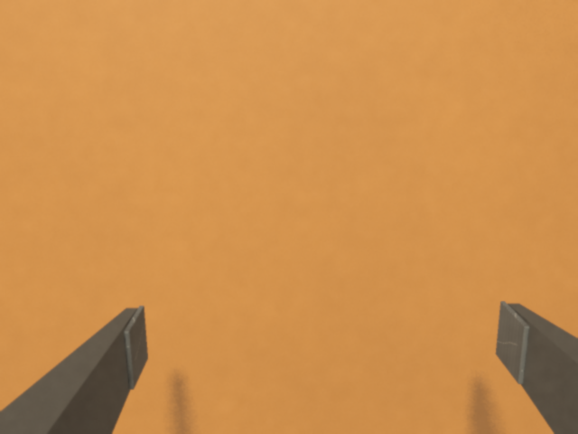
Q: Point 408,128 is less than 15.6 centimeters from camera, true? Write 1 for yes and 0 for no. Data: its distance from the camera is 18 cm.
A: 0
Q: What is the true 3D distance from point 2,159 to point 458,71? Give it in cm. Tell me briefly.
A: 14.6 centimeters
